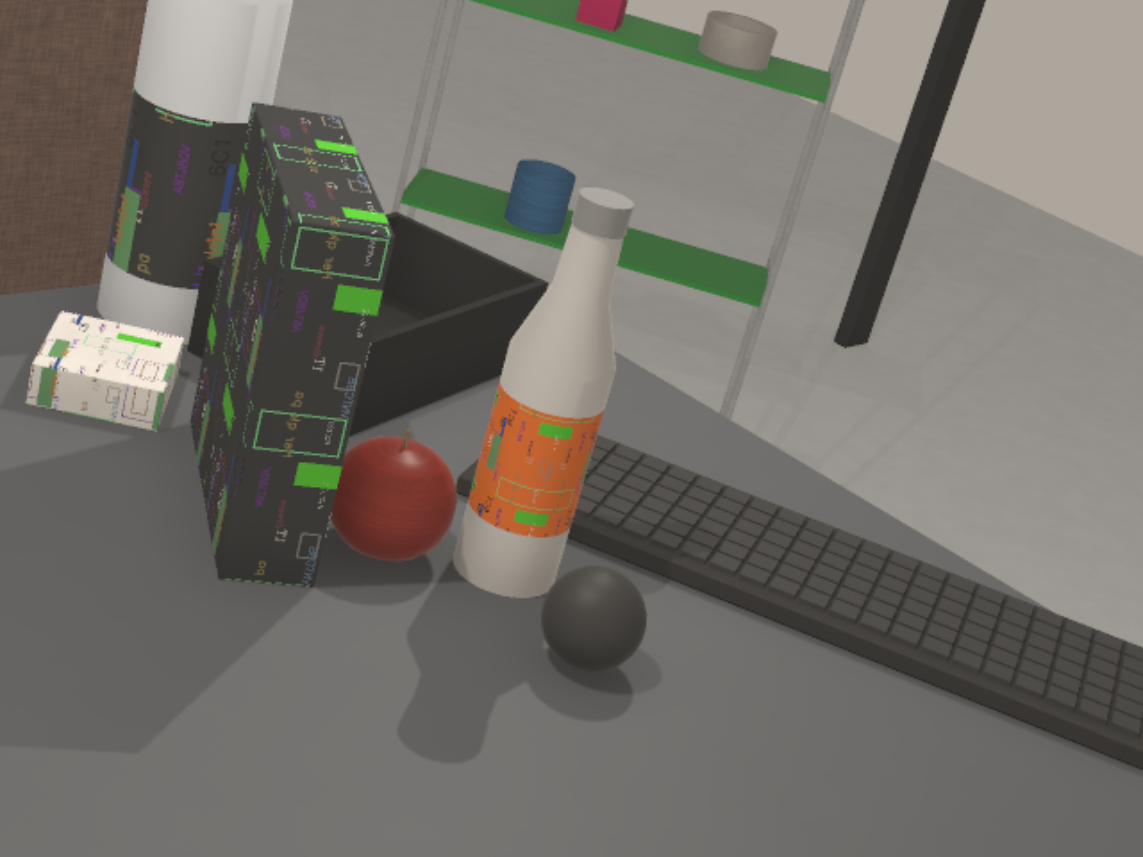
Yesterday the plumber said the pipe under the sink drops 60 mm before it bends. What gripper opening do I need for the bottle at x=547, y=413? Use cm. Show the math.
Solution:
Distance ≈ 106.7 cm
Edges: (500, 377), (605, 407)
Span in pixels = √((605 - 500)² + (407 - 377)²) = 109 px
Focal length ≈ 1960 px
Real span = distance × span in pixels / focal length = 106.7 × 109 / 1960 = 5.9 cm
